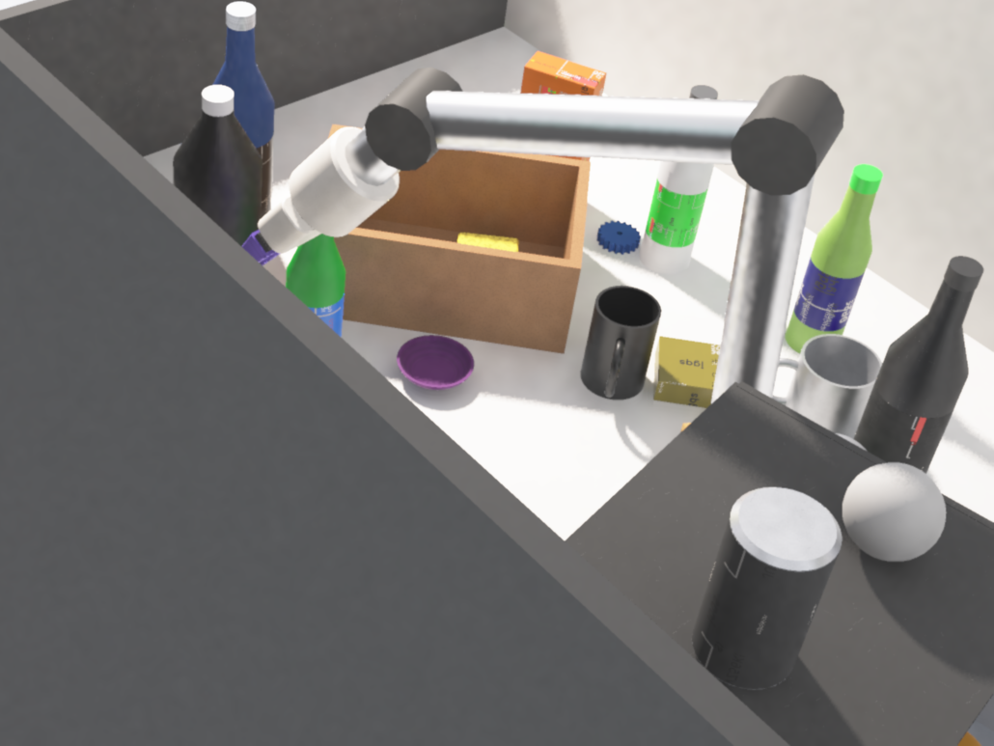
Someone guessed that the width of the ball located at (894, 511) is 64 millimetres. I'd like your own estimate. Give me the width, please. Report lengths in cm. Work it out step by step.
Depth ≈ 105.7 cm
Opposite edges: (842, 511), (945, 511)
Size in the image = 945 - 842 = 103 px
Focal length ≈ 1590 px
True size = depth × size in the image / focal length = 105.7 × 103 / 1590 = 6.8 cm
